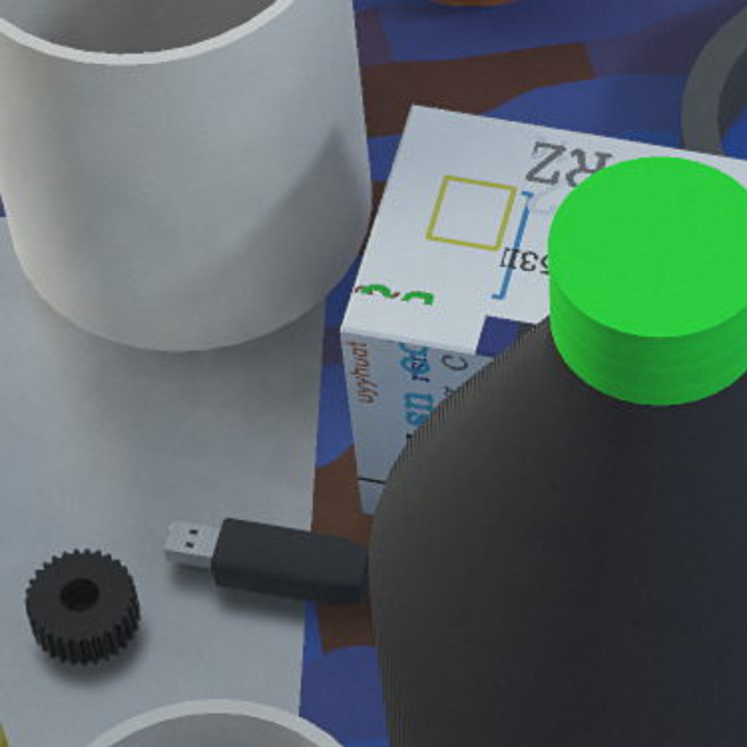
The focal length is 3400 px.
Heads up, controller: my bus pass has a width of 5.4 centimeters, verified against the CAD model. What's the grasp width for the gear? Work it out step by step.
Distance from the camera ≈ 77.0 cm
Edges: (29, 621), (137, 594)
Apparent size = √((137 - 29)² + (621 - 594)²) = 111 px
Real size = distance from the camera × apparent size / focal length = 77.0 × 111 / 3400 = 2.5 cm
